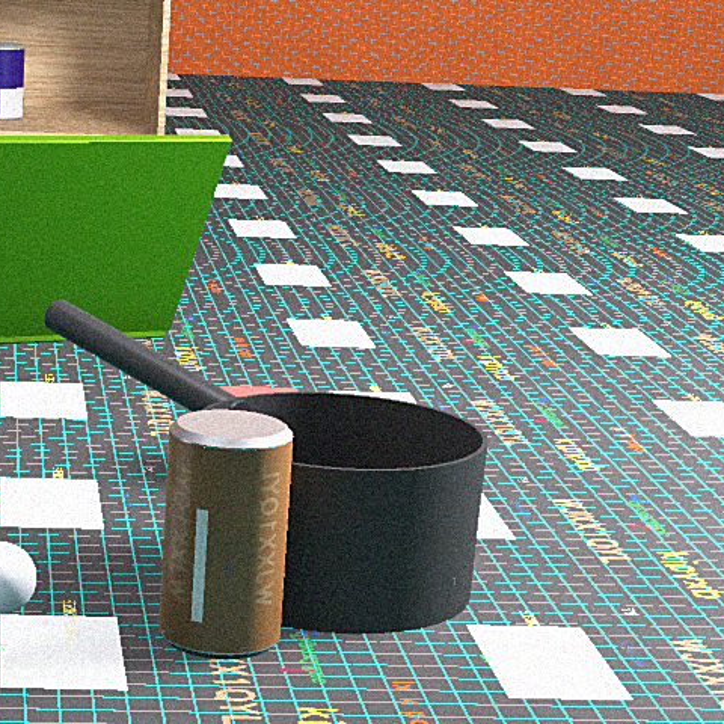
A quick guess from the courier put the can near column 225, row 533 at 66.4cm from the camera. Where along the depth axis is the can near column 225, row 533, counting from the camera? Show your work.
Actual span ≈ 6.4 cm
Edge pixels: (165, 531), (285, 537)
Apparent span = sqrt((285 - 165)^2 + (537 - 531)^2) = 120 px
Focal length ≈ 2160 px
Depth = focal length * actual span / apparent span = 2160 * 6.4 / 120 = 115.2 cm
